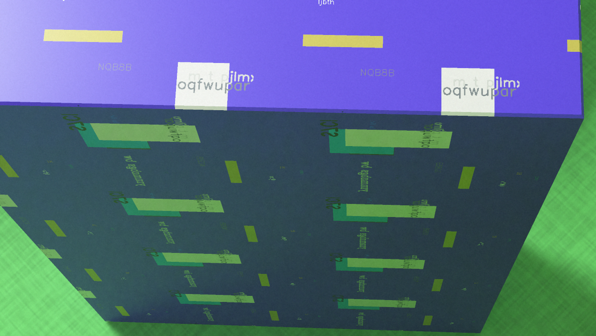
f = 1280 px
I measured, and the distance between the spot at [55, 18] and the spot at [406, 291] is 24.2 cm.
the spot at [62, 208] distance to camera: 45.1 cm
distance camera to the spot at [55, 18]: 36.2 cm
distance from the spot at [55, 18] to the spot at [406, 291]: 24.2 cm
